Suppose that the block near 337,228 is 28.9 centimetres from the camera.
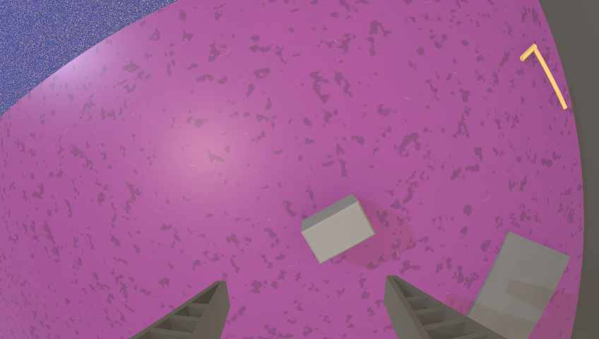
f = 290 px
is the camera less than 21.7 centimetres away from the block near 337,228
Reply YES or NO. NO
